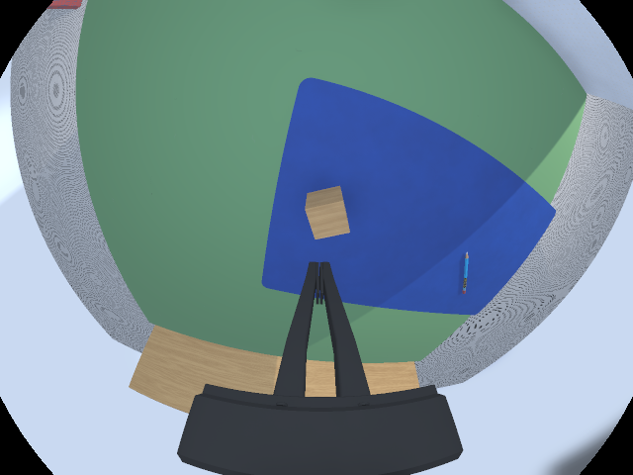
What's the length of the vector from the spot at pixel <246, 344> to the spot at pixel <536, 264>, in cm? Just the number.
275.9

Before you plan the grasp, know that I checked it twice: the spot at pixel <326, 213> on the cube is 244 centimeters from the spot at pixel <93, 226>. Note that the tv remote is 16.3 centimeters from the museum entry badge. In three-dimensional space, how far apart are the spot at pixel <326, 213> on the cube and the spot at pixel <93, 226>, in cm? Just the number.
244

